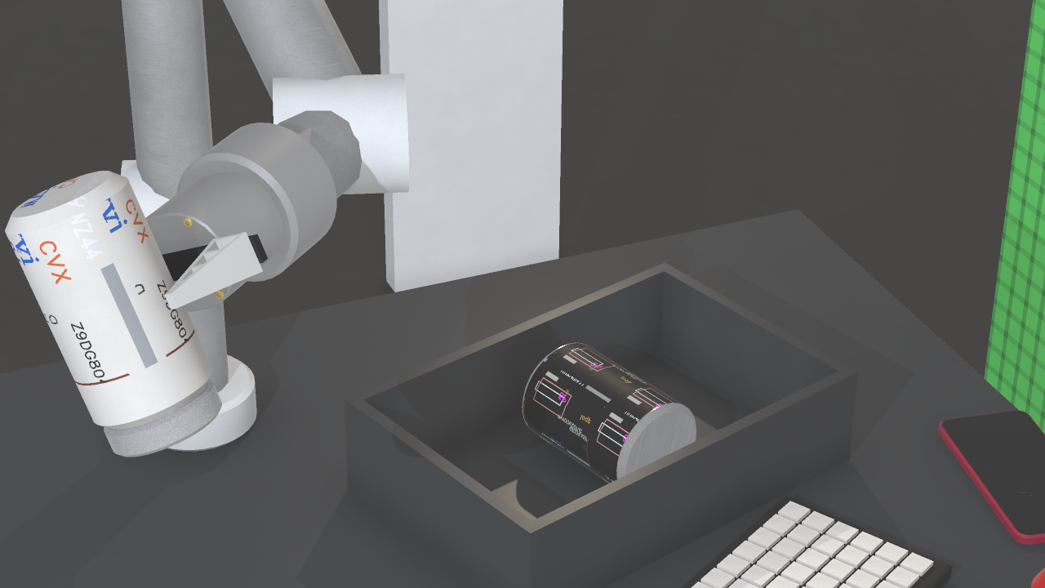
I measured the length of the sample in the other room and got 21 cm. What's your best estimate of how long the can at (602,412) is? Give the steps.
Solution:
Distance ≈ 160.7 cm
Edge pixels: (535, 370), (664, 456)
Apparent size = sqrt((664 - 535)^2 + (456 - 370)^2) = 155 px
Focal length ≈ 2300 px
Actual size = distance * apparent size / focal length = 160.7 * 155 / 2300 = 10.8 cm
